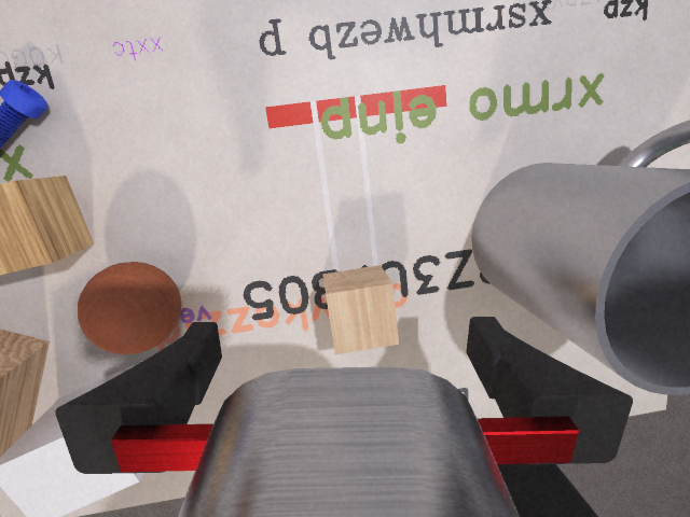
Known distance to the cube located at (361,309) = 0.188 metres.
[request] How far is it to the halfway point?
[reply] 0.094 metres
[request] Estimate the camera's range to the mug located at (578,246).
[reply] approx. 0.136 metres
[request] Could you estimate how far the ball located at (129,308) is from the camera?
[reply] approx. 0.168 metres
